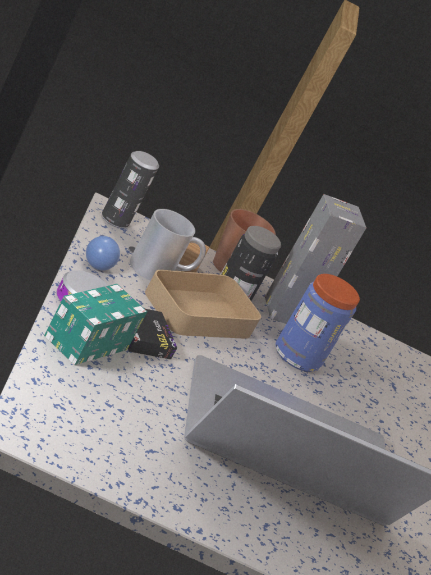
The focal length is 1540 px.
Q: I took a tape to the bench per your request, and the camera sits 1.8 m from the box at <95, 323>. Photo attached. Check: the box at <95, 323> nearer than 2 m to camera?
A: Yes.
